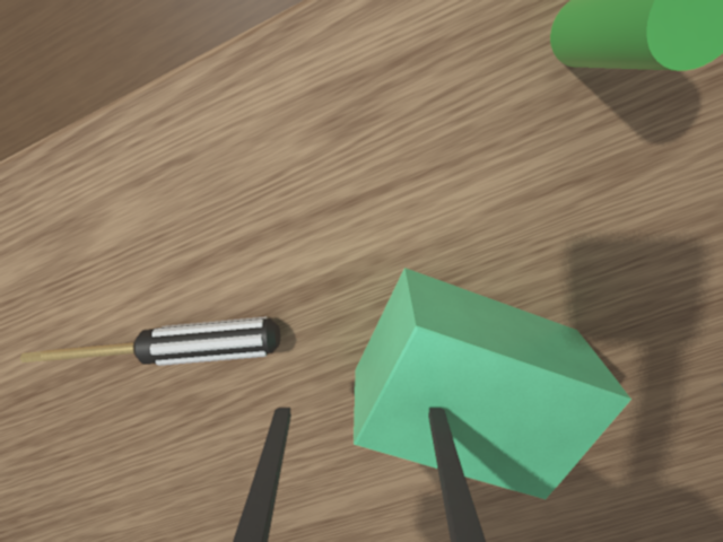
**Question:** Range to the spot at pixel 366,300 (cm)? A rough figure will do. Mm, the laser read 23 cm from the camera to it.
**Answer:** 23 cm.

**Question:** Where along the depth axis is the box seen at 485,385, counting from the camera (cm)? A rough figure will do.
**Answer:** 18 cm.

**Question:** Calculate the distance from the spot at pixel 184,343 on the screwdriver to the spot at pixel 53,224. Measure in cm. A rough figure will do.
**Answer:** 9 cm.

